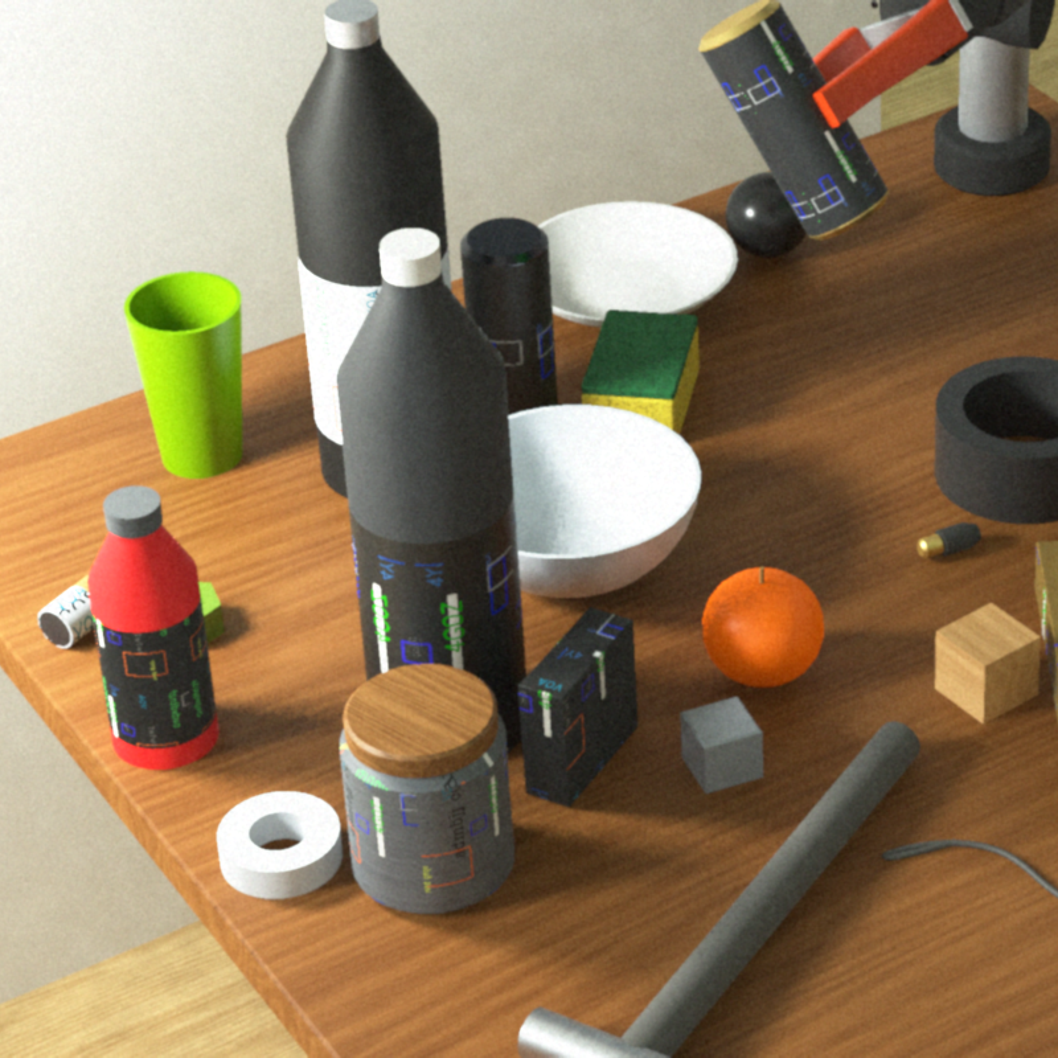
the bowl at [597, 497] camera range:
7.1 ft.
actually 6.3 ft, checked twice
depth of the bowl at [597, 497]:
6.3 ft.
